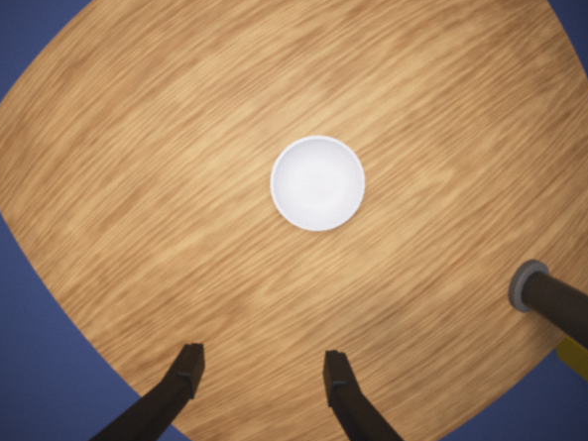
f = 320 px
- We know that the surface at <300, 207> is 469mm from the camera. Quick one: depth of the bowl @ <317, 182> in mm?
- 466mm
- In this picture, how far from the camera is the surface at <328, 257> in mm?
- 493mm
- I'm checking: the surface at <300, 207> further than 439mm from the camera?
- yep
